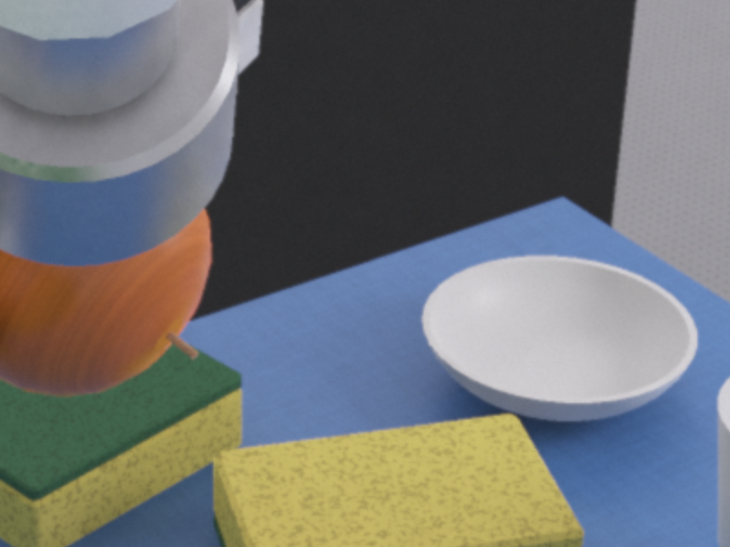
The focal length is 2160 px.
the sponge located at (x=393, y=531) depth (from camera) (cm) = 73.1
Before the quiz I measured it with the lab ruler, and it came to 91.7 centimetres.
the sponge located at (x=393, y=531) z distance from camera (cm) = 91.7
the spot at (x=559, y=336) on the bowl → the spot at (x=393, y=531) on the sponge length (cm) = 23.6
